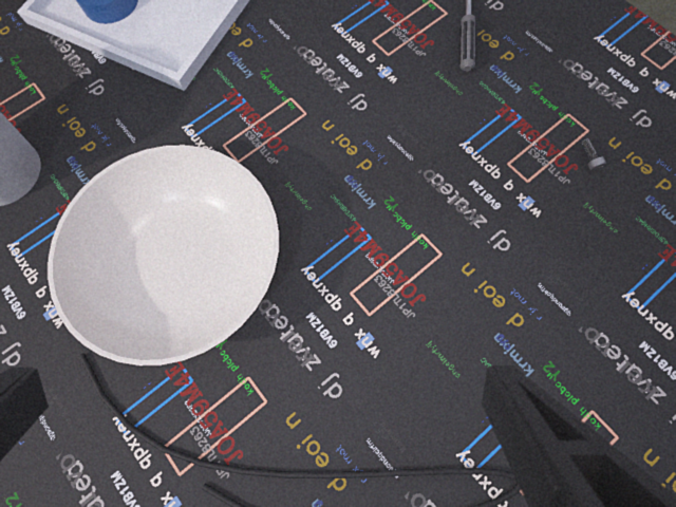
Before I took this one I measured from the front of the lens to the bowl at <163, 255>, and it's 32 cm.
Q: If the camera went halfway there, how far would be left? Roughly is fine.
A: That comes to 16 cm.
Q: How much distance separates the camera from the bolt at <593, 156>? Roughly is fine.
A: That's 33 cm.
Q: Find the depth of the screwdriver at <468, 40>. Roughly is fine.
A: The camera is 36 cm from the screwdriver at <468, 40>.
